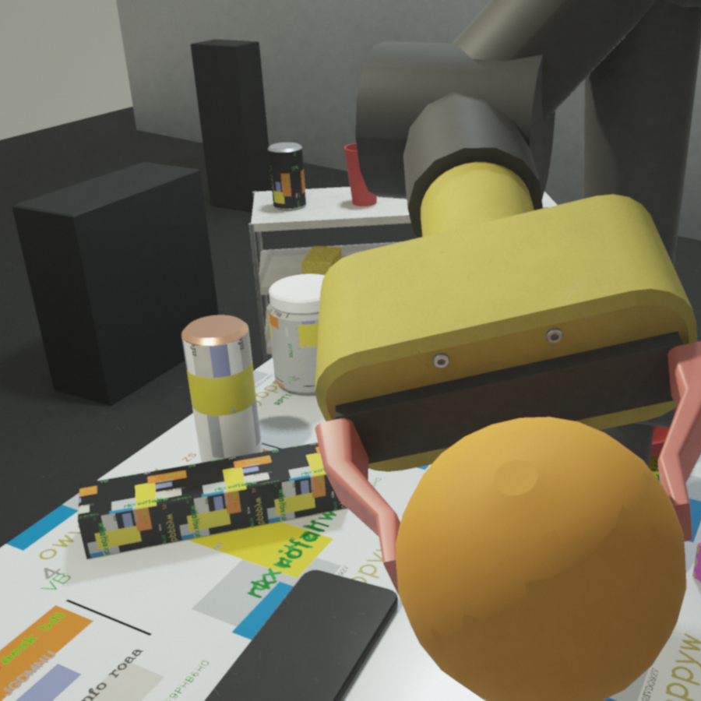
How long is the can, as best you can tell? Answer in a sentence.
The span of the can along its longest direction is 11.8 cm.

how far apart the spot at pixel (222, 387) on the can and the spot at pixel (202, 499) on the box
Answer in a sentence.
The direct distance between the spot at pixel (222, 387) on the can and the spot at pixel (202, 499) on the box works out to 9.3 cm.

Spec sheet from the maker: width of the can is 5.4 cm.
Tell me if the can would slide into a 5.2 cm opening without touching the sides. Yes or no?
No

